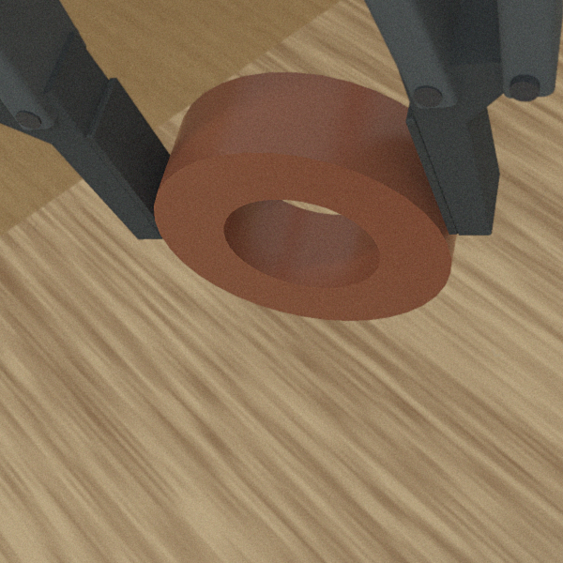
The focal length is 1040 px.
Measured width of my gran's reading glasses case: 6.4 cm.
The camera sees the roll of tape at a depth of 18.3 cm.
